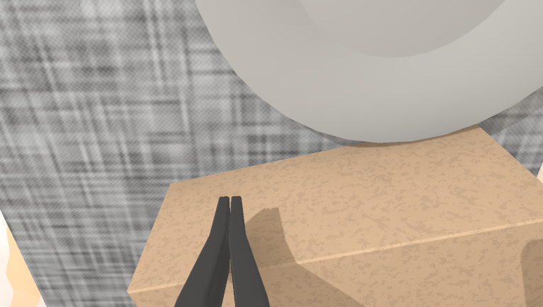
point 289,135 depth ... 20.3 centimetres
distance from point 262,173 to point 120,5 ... 10.6 centimetres
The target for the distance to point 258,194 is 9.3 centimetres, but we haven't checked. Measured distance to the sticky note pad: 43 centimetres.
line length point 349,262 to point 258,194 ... 6.1 centimetres
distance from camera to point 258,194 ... 18.6 centimetres
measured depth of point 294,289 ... 14.9 centimetres
